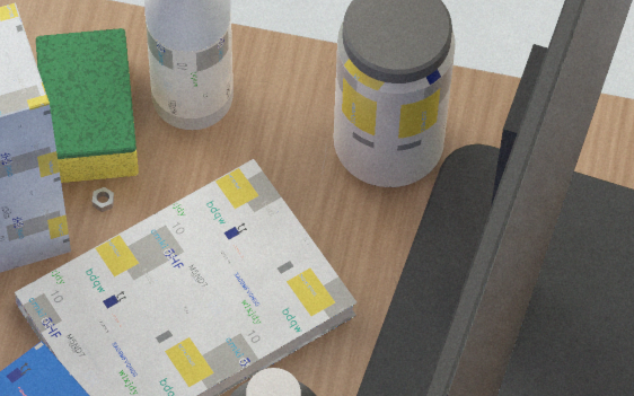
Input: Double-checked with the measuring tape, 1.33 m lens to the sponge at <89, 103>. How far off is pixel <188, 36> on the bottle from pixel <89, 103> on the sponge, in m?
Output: ~0.079 m.
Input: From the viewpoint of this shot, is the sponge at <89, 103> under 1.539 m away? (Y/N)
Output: Y.
